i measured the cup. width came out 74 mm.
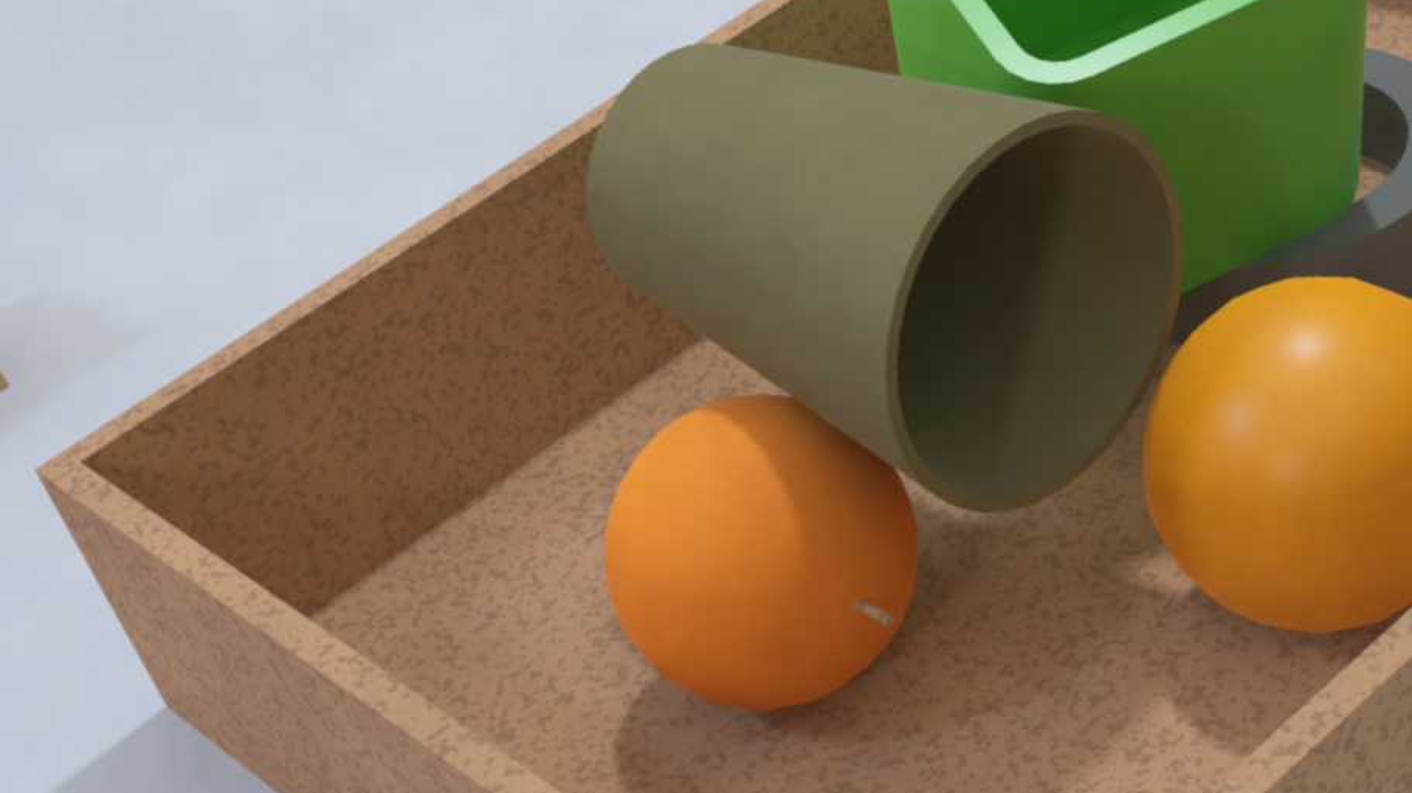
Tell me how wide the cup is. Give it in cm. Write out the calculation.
True span ~ 7.4 cm, as given
Answer: 7.4 cm
